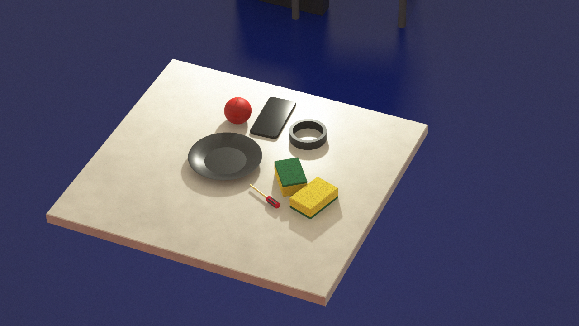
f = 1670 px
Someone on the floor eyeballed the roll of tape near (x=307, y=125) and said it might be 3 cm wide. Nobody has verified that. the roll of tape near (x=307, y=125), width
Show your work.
Distance from the camera ≈ 412.6 cm
Endpoints: (289, 134), (326, 134)
Size in the image = 326 - 289 = 37 px
Physical size = distance from the camera * size in the image / focal length = 412.6 * 37 / 1670 = 9.1 cm
